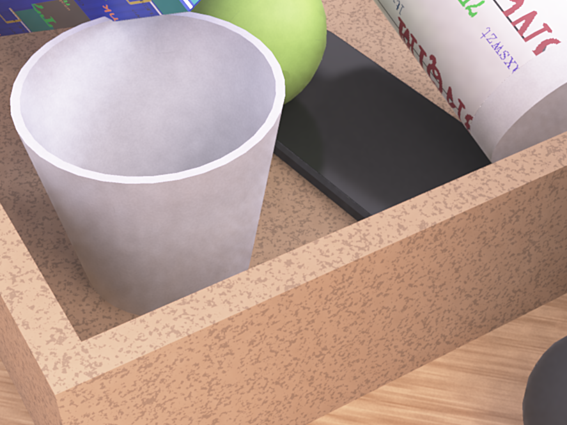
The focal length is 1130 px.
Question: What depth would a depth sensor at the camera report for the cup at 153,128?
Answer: The camera is separated from the cup at 153,128 by 44.2 cm.

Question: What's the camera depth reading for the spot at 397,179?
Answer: The spot at 397,179 is at a depth of 46 cm.

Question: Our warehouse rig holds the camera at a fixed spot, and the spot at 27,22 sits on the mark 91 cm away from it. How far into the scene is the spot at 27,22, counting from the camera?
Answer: Seen from the camera, the spot at 27,22 lies at a depth of 91 cm.

